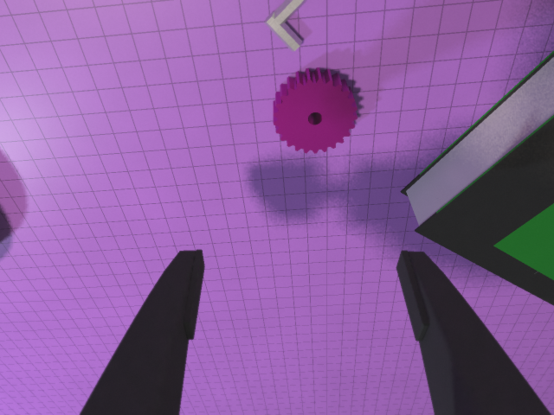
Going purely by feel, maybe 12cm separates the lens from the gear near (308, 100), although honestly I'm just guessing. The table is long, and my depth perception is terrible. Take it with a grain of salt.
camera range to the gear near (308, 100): 16.7cm.
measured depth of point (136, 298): 26.4cm.
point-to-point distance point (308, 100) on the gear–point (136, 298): 17cm.
